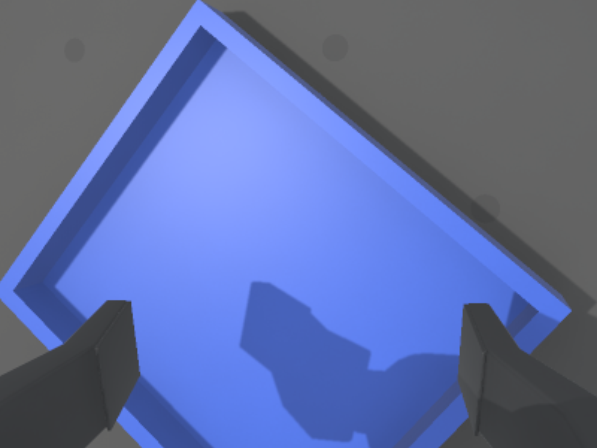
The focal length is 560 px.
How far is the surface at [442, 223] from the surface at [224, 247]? About 2.5 in
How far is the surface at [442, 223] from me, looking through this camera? About 5.3 in
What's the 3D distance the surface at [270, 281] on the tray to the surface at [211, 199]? About 1.2 in
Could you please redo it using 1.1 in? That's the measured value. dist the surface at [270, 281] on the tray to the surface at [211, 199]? 1.1 in
